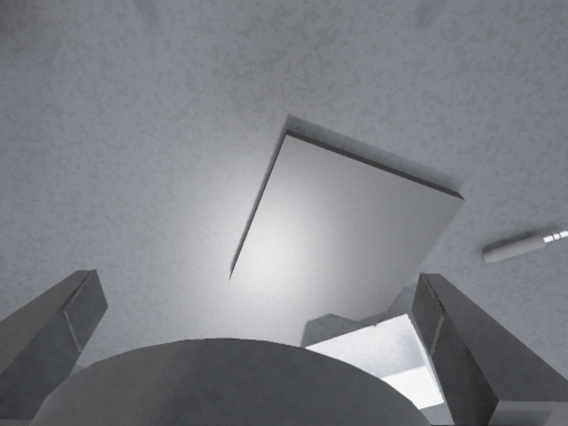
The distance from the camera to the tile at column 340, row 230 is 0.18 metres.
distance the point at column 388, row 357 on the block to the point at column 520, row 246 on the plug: 0.09 metres.
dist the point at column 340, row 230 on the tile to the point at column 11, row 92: 0.158 metres.
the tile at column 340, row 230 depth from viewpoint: 0.18 metres.
